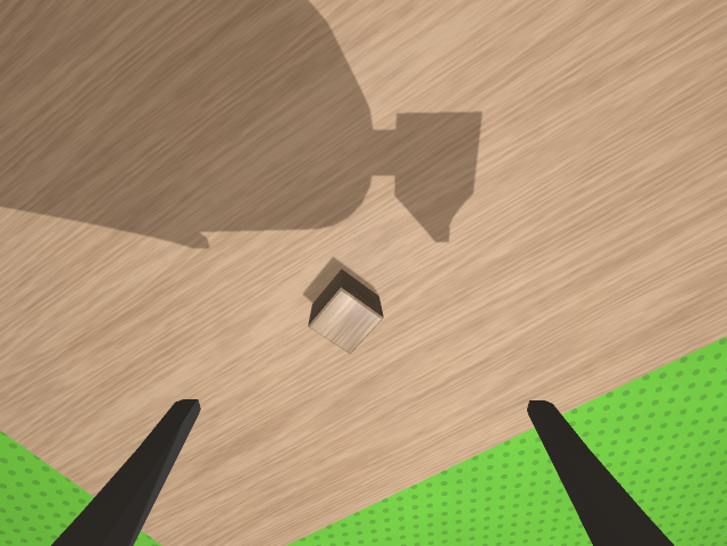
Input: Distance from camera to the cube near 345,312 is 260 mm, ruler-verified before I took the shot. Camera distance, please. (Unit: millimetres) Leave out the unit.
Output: 260
